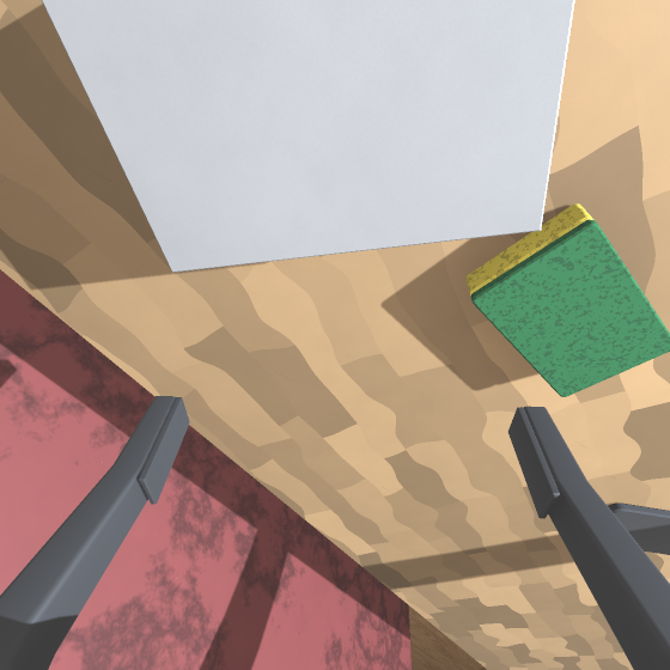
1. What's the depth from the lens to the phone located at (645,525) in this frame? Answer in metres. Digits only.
0.396
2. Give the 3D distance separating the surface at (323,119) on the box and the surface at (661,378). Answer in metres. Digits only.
0.29
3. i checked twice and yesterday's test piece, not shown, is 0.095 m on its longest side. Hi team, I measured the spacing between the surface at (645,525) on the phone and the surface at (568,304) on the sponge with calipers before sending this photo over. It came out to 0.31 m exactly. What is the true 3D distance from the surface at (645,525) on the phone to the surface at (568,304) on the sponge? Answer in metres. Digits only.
0.31
